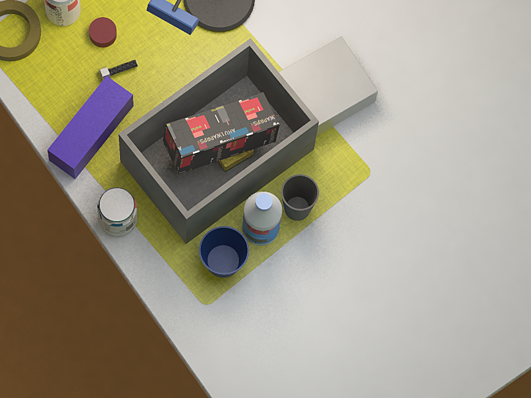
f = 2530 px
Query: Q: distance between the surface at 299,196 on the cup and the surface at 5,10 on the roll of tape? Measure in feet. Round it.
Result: ~2 ft.
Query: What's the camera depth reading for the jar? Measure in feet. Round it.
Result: ~15 ft.
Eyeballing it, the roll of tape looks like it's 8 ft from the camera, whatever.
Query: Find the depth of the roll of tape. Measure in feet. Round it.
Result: ~16 ft.
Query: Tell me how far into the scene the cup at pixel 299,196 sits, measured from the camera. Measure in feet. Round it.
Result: ~15 ft.
